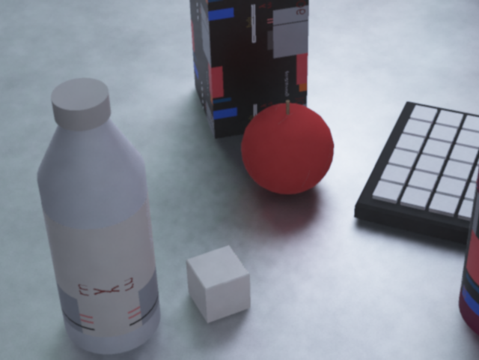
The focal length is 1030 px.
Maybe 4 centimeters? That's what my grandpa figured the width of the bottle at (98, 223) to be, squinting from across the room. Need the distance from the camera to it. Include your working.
Real span ≈ 5.8 cm
Opposite edges: (46, 225), (149, 206)
Apparent span = sqrt((149 - 46)^2 + (225 - 206)^2) = 105 px
Distance from the camera = focal length * real span / apparent span = 1030 * 5.8 / 105 = 56.9 cm
